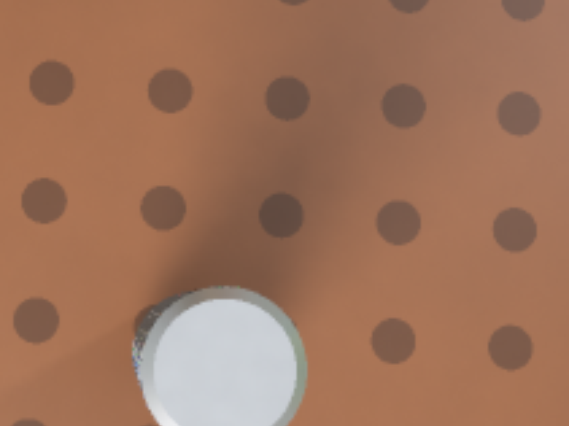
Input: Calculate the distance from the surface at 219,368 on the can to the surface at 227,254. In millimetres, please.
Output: 141 millimeters
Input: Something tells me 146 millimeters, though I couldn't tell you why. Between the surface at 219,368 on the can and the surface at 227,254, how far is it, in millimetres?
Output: 141 millimeters
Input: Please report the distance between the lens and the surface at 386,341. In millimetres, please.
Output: 504 millimeters
